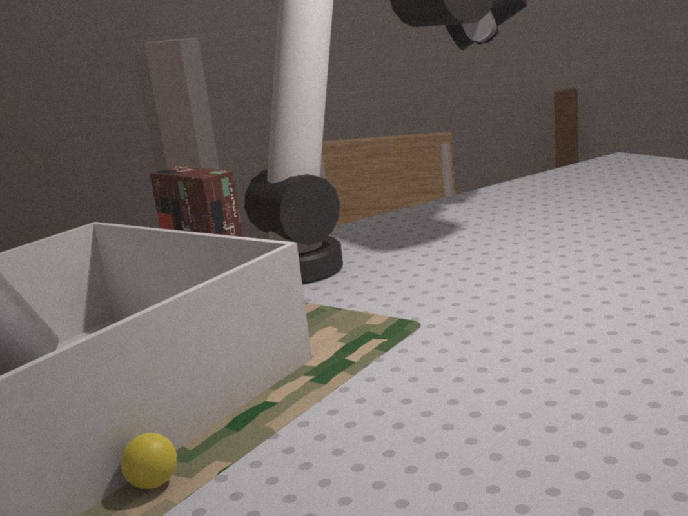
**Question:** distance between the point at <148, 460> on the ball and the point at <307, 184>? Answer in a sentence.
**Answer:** The straight-line distance between the point at <148, 460> on the ball and the point at <307, 184> is 47.1 cm.

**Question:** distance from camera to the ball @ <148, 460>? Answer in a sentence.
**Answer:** Along the camera's viewing axis, the ball @ <148, 460> is 54.8 cm out.

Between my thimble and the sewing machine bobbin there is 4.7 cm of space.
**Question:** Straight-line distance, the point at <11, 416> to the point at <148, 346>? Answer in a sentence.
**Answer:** From the point at <11, 416> to the point at <148, 346> it is 11.4 cm.

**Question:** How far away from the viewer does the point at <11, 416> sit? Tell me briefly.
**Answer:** The depth at the point at <11, 416> is 49.7 cm.

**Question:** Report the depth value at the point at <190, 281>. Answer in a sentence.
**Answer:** In camera coordinates, the point at <190, 281> has a depth of 81.2 cm.

